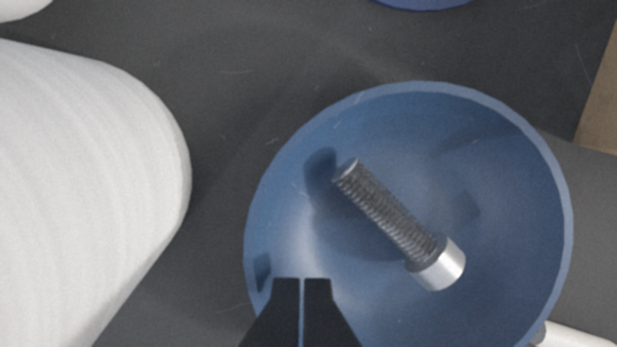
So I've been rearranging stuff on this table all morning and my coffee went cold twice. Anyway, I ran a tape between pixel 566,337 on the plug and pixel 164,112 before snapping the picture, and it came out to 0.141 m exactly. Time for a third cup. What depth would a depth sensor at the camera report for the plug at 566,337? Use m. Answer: 0.129 m.
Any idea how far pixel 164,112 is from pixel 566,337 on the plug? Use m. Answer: 0.141 m.
